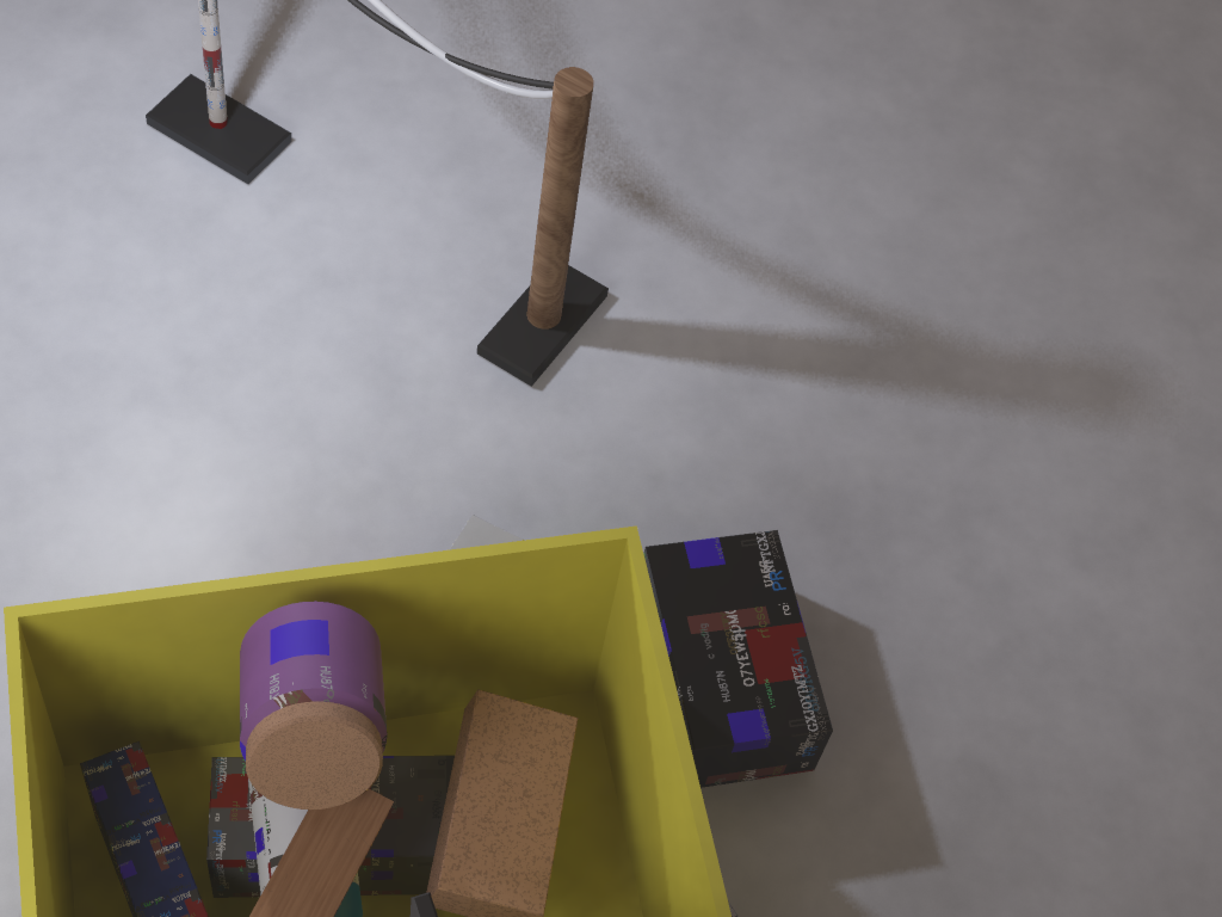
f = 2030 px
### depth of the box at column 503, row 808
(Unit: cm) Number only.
126.6

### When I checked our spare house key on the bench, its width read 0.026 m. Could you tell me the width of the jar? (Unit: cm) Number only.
8.2

